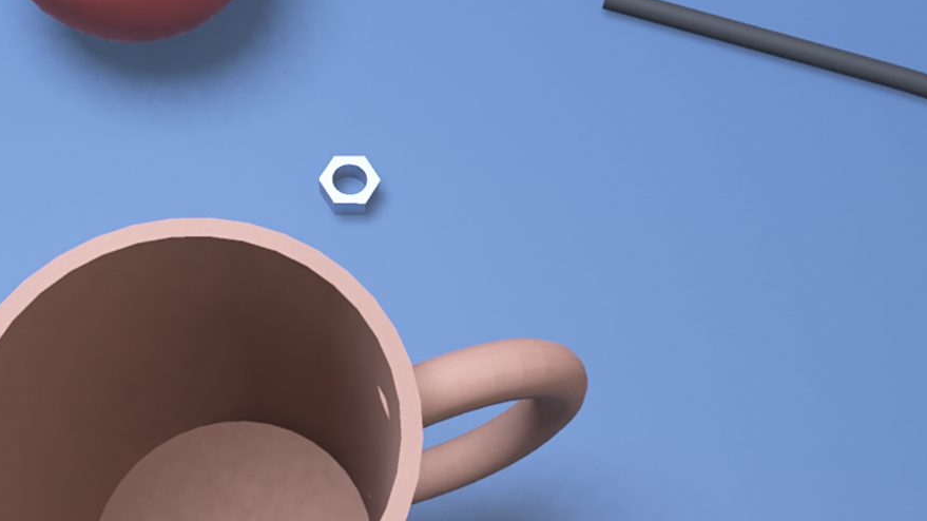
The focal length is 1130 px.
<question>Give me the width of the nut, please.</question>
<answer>I'd put it at 0.6 inches.</answer>
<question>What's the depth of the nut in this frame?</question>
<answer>Around 11.1 inches.</answer>
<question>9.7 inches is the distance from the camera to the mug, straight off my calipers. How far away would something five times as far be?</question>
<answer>Going by the figure you gave, it's 48.5 inches.</answer>
